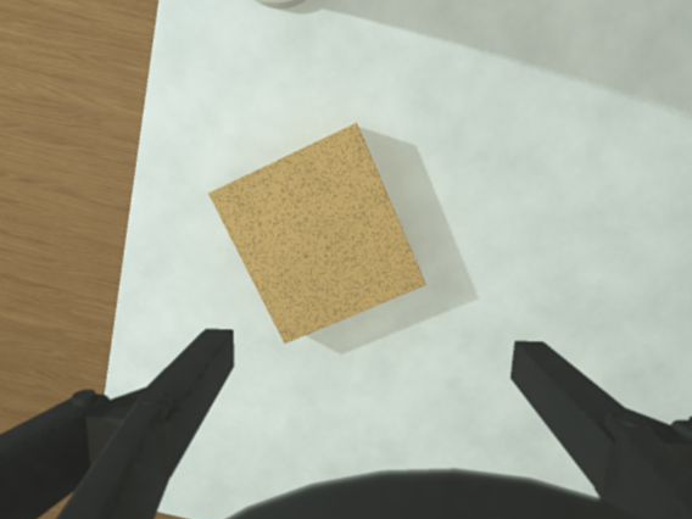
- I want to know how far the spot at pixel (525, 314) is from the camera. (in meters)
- Approx. 0.483 m
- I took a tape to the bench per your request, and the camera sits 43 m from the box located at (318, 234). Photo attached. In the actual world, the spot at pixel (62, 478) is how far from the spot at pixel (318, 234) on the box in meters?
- Approx. 0.338 m
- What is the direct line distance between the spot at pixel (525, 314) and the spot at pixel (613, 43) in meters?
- Approx. 0.275 m
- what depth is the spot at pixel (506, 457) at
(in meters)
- Approx. 0.522 m
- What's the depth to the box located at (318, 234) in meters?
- It looks closer to 0.419 m, so I'd double-check that 43 m.
